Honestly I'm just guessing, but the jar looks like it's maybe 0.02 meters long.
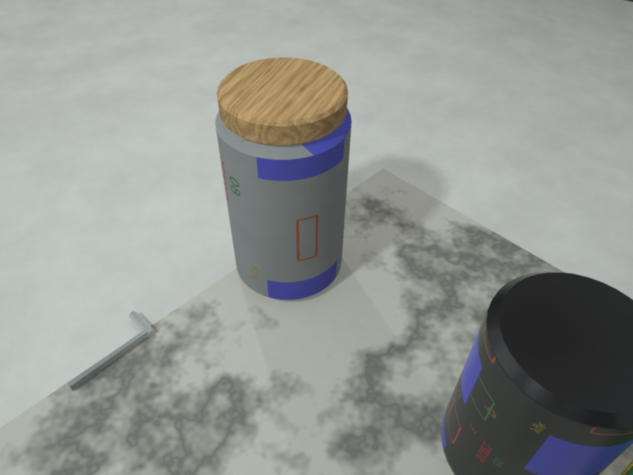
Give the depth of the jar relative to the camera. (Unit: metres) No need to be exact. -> 0.27 meters
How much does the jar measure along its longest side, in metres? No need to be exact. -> 0.15 meters
